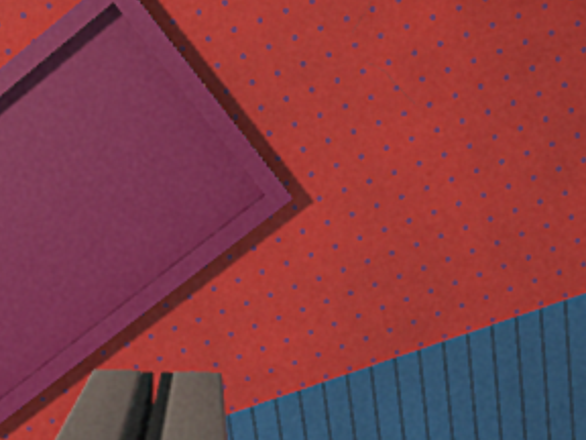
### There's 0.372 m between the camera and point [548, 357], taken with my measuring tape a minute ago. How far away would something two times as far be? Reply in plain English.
That comes to 0.744 m.

